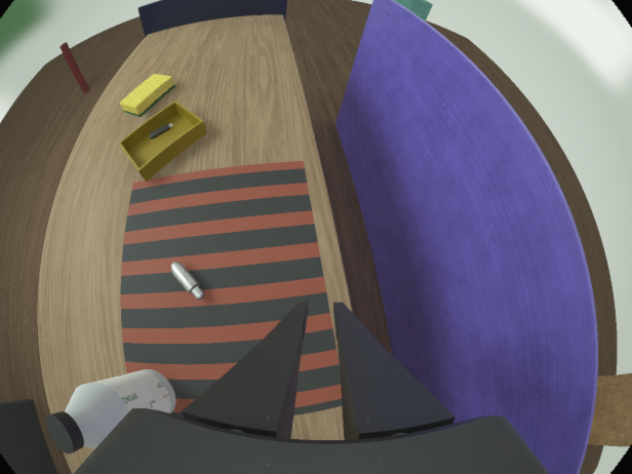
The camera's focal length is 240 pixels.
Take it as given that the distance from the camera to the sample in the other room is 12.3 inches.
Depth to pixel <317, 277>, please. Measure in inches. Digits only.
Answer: 10.8
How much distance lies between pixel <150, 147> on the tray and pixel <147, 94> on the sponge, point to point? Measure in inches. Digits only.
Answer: 5.3
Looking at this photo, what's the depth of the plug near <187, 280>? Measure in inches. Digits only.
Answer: 9.1
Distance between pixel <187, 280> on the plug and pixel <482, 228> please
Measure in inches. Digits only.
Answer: 20.1
